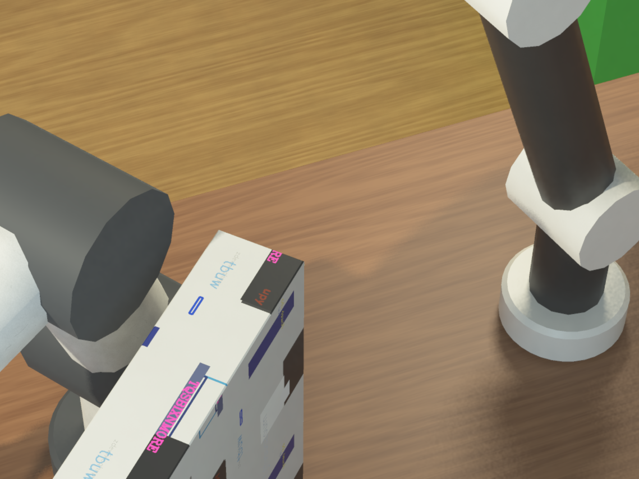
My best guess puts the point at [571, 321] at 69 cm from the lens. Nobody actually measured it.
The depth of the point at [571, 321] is 143 cm.
